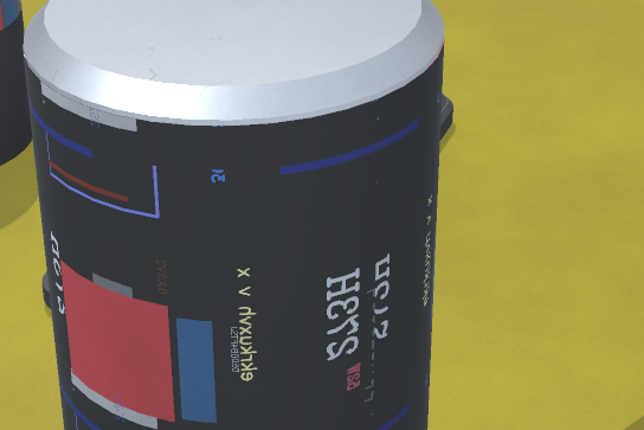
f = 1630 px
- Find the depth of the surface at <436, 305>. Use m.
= 0.406
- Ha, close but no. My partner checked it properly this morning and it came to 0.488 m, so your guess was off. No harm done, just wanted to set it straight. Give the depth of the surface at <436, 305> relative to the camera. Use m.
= 0.488
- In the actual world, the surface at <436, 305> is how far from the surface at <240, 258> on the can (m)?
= 0.173
